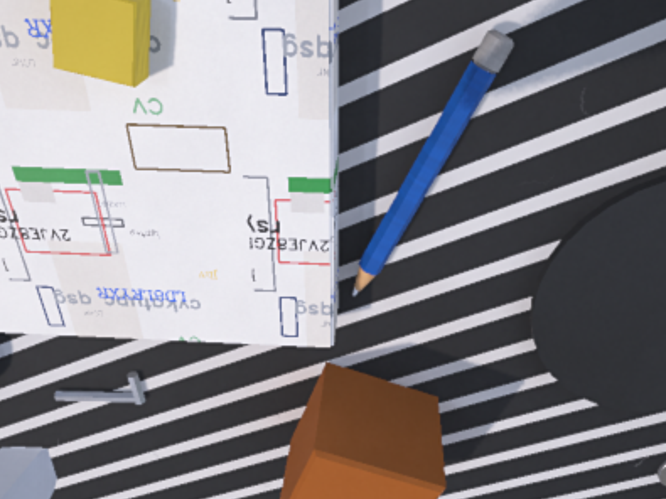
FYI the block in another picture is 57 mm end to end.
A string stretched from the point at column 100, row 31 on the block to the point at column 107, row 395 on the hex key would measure 151 mm.
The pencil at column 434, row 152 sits 177 mm from the camera.
